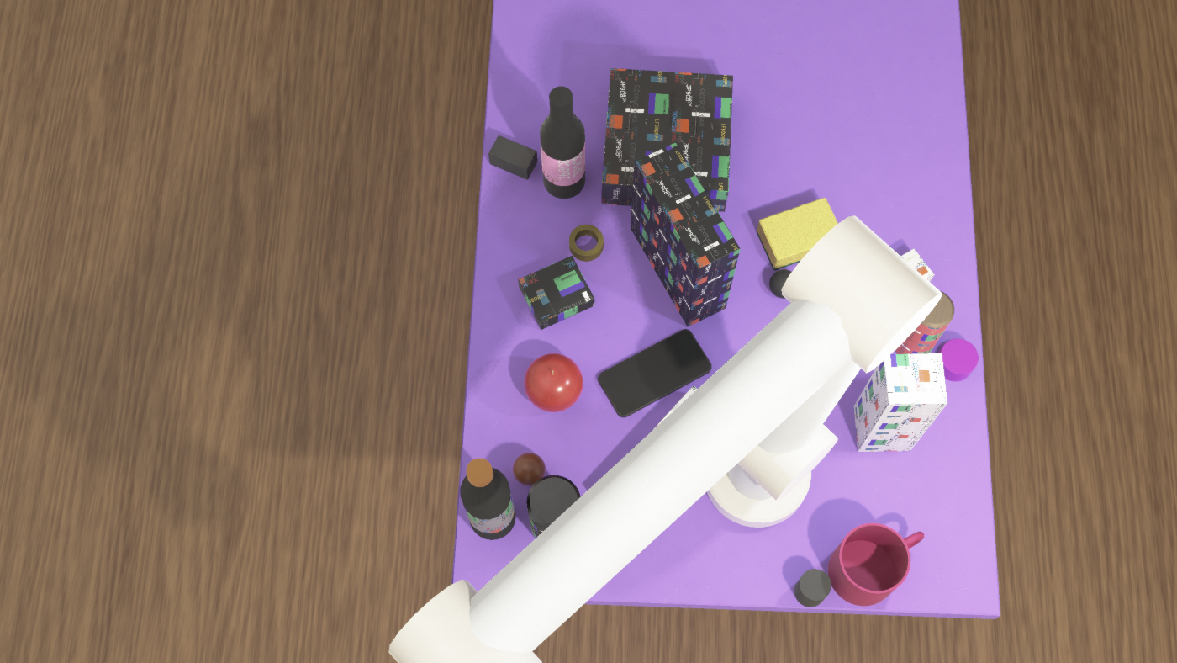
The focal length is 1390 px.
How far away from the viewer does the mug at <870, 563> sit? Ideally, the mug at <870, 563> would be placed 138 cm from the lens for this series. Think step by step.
Real span ≈ 9.7 cm
Edges: (838, 546), (906, 576)
Span in the image = sqrt((906 - 838)^2 + (576 - 546)^2) = 74 px
Depth = focal length * real span / span in the image = 1390 * 9.7 / 74 = 182.2 cm
